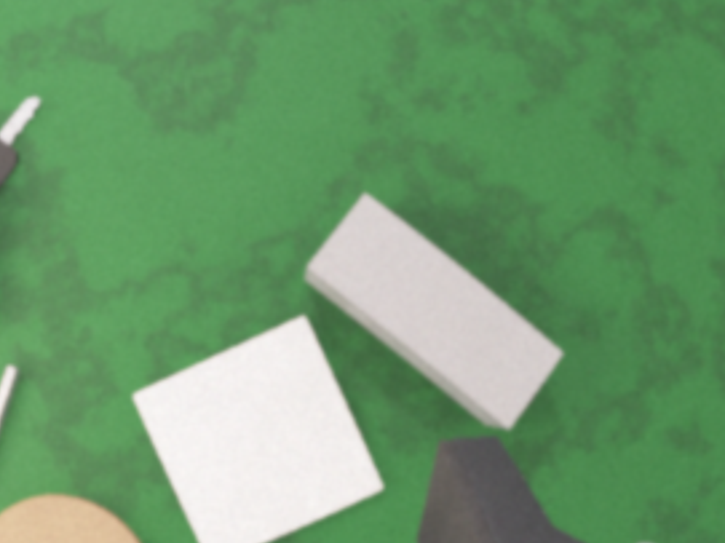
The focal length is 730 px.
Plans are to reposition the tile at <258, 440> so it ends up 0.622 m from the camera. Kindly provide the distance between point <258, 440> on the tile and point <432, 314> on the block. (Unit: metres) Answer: 0.092
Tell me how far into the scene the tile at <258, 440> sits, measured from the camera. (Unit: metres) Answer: 0.305
